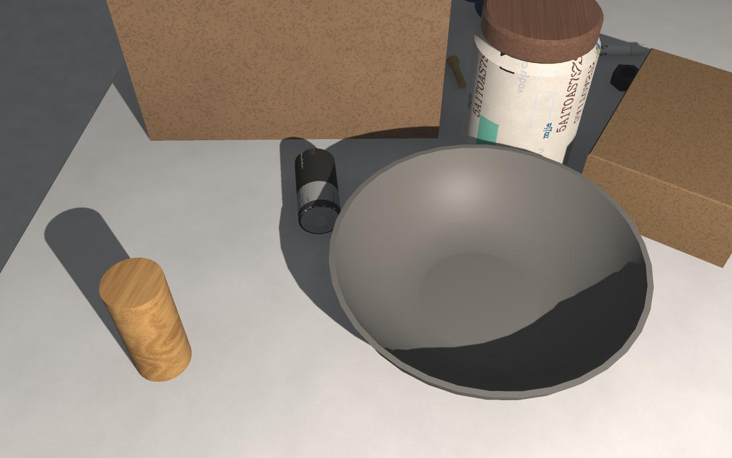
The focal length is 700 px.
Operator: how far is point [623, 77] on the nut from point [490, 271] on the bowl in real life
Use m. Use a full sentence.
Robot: The distance from point [490, 271] on the bowl to point [623, 77] on the nut is 0.21 m.
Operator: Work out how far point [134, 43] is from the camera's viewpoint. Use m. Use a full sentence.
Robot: The z-distance from the camera to point [134, 43] is 0.429 m.
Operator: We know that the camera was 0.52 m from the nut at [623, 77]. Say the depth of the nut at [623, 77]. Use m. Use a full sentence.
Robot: Along the camera's viewing axis, the nut at [623, 77] is 0.52 m out.
